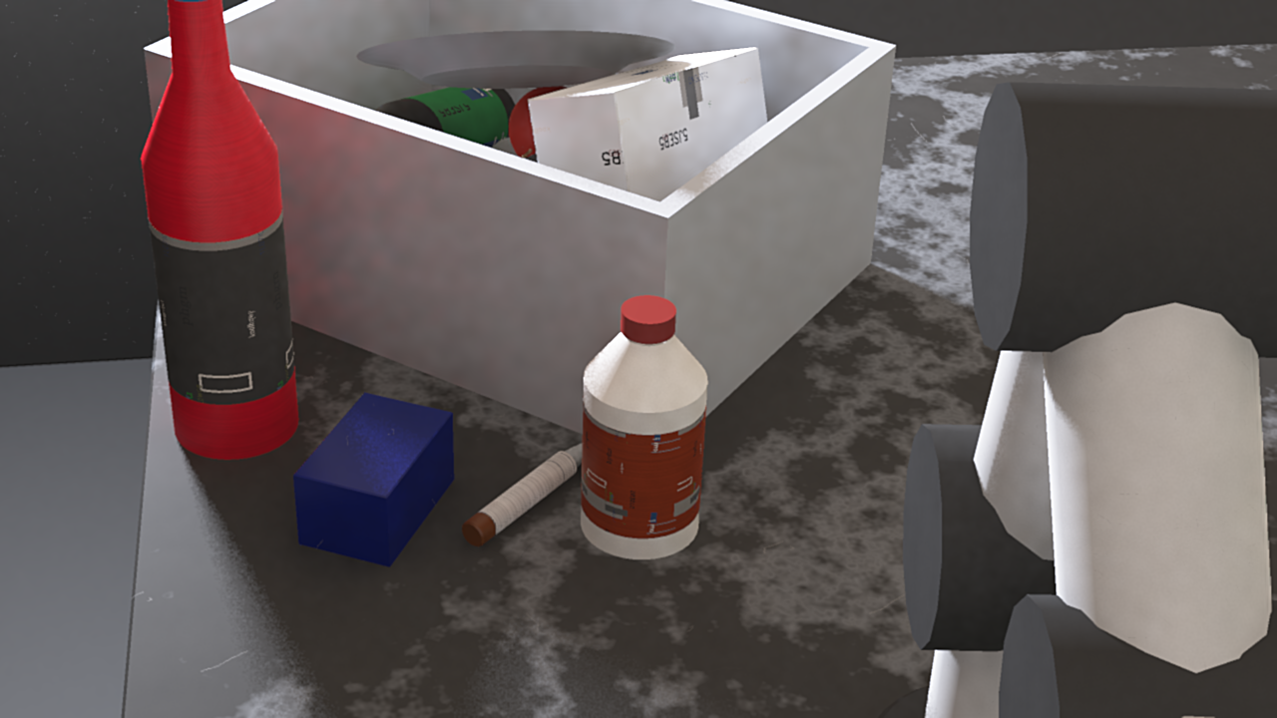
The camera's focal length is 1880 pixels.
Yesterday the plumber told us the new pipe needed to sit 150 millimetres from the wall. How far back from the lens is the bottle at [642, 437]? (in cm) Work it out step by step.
Actual span ≈ 6.7 cm
Opposite edges: (583, 425), (704, 429)
Span in the image = sqrt((704 - 583)^2 + (429 - 425)^2) = 121 px
Distance from the camera = focal length * actual span / span in the image = 1880 * 6.7 / 121 = 104.1 cm
